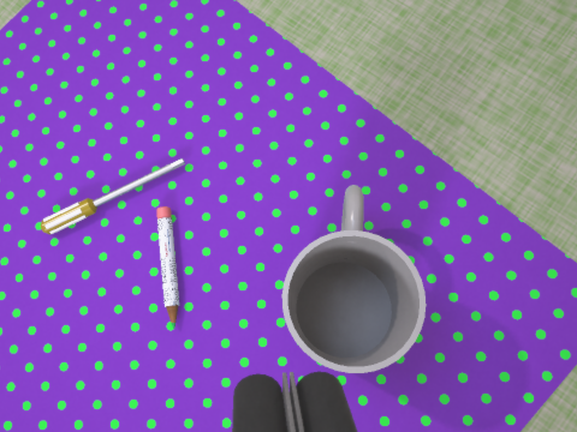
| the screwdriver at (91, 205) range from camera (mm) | 379 |
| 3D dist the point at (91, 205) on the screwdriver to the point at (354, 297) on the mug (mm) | 206 |
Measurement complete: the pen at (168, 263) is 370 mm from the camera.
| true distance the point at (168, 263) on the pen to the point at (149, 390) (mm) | 92 |
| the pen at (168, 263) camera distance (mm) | 370 |
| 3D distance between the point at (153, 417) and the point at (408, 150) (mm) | 268 |
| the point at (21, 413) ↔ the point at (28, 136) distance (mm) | 217 |
